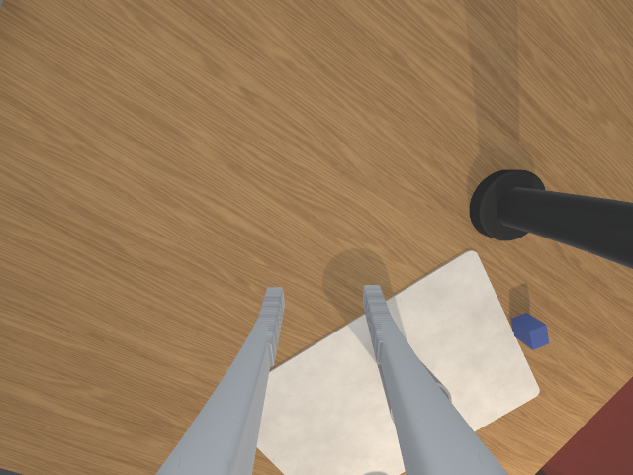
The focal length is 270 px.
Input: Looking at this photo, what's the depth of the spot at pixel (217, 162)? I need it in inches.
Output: 12.1
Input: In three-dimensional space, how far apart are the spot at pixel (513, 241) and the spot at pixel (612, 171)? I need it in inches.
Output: 6.2
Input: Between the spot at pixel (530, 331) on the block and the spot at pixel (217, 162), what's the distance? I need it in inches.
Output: 18.4
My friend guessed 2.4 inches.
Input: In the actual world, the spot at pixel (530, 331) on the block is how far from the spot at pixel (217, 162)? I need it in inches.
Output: 18.4
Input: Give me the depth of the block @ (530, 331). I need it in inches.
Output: 14.7
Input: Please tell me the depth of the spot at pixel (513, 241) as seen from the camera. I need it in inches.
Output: 14.7
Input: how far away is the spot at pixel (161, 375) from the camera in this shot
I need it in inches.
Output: 14.6
